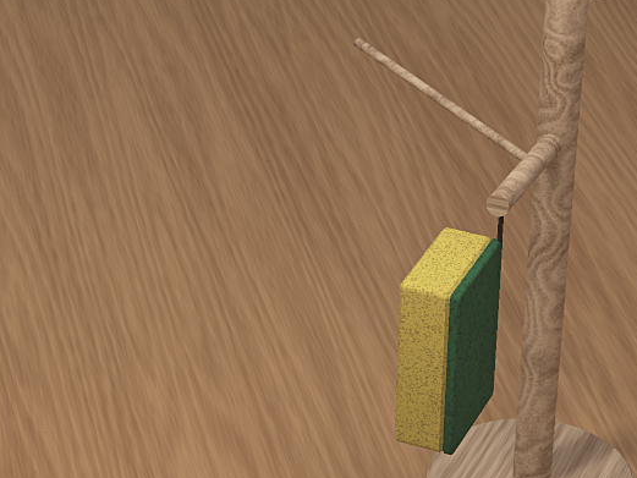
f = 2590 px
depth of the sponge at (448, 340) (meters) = 1.44
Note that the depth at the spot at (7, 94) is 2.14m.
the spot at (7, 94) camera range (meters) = 2.14
